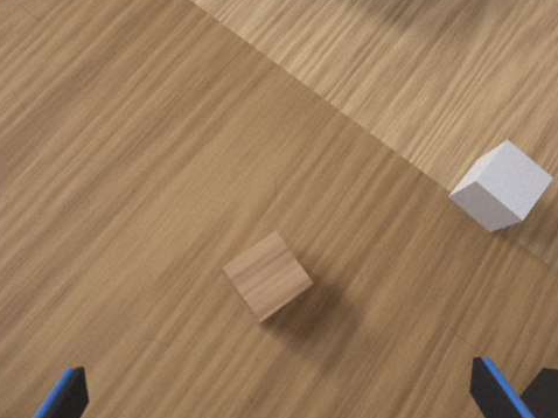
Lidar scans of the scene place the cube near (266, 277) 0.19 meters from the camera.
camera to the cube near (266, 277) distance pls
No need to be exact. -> 0.19 meters
